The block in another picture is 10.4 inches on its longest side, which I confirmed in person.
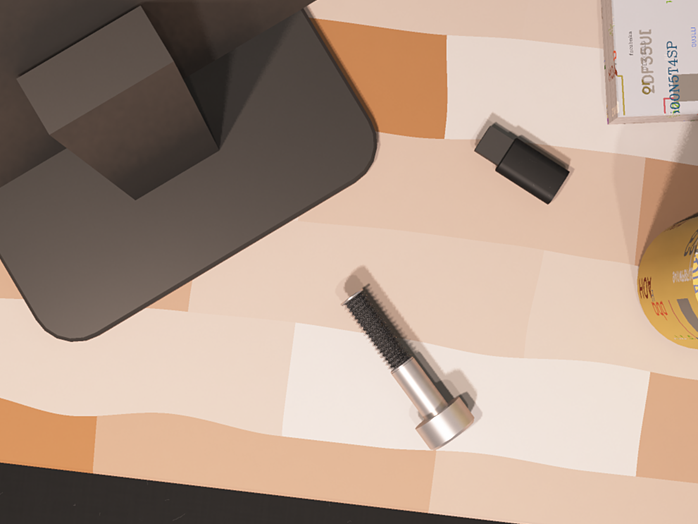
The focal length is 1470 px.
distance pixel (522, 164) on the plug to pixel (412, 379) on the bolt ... 5.4 inches.
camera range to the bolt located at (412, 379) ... 32 inches.
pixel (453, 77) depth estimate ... 33.3 inches.
